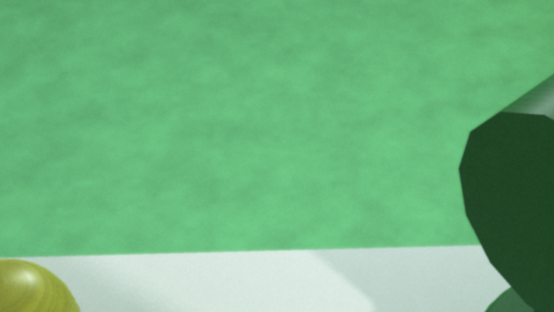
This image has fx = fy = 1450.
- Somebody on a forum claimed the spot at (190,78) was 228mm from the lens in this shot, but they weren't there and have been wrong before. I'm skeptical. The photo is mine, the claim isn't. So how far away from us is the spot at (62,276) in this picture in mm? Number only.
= 802
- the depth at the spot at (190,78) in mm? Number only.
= 2361
